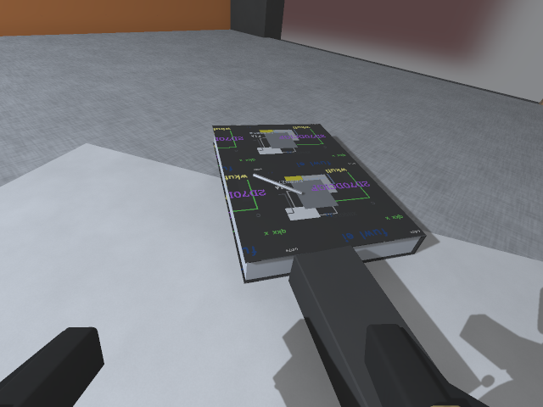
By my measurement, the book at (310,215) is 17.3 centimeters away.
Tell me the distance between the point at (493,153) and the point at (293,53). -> 53.8 centimeters
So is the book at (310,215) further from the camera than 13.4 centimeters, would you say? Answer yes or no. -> yes
